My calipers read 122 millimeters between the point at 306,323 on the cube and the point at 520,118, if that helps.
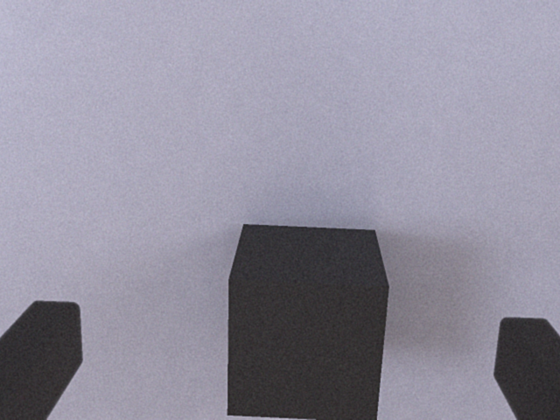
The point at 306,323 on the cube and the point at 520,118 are 122 millimeters apart.
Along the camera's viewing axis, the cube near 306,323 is 252 millimeters out.
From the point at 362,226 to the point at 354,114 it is 49 millimeters.
